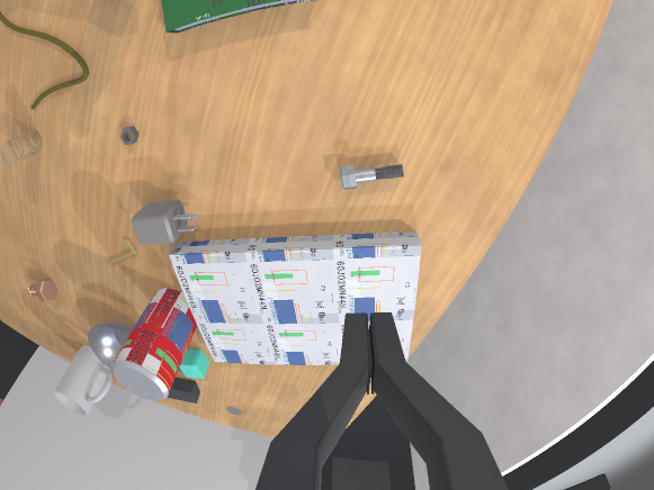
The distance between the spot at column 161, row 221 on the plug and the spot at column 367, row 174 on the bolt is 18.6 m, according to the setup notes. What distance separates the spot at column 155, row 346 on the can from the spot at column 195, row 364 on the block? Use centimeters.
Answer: 12.3 centimetres.
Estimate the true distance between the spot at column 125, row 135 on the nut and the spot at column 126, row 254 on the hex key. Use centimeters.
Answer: 14.2 centimetres.
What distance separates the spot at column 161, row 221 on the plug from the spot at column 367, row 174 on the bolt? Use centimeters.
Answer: That 18.6 m doesn't fit this picture. I'd estimate 18.6 centimetres.
